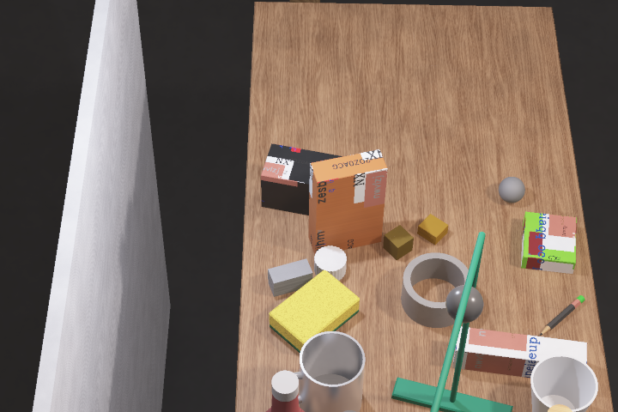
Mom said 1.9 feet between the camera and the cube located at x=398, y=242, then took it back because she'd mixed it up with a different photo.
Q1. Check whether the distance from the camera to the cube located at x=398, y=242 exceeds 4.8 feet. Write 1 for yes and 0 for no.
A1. 1

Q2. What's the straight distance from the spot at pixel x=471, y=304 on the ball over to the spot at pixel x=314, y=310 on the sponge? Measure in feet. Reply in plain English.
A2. Close to 1.4 feet.

